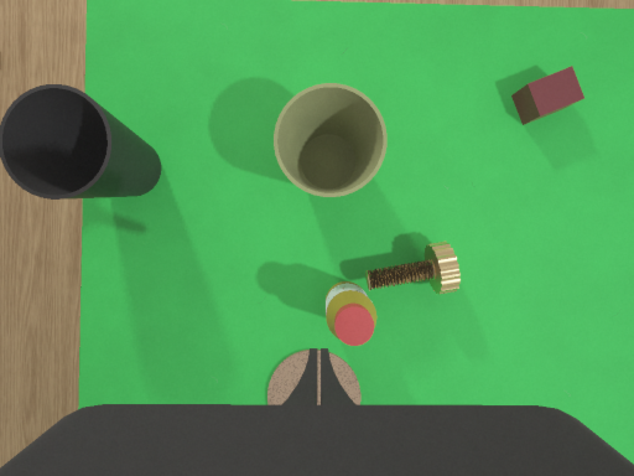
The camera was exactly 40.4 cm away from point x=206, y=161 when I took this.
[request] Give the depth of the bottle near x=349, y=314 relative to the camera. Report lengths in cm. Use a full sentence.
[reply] The bottle near x=349, y=314 has a depth from the camera of 30.2 cm.
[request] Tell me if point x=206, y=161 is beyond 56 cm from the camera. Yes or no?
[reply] no
